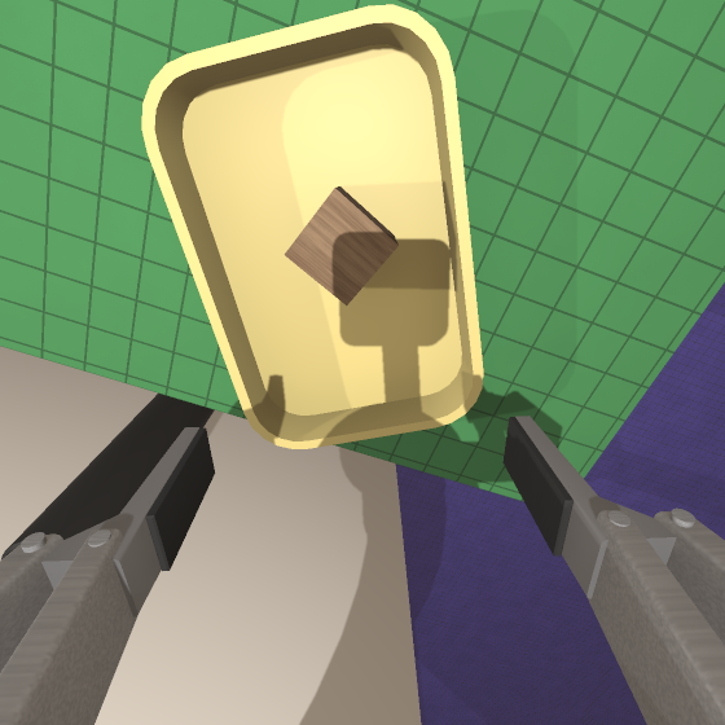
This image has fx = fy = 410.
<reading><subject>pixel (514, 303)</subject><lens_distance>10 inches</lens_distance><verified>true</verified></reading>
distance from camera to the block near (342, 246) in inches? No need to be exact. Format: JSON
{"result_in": 8}
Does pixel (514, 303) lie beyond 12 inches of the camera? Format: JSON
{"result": false}
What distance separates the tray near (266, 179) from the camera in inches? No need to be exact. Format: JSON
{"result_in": 9}
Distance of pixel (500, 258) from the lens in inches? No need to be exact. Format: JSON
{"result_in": 10}
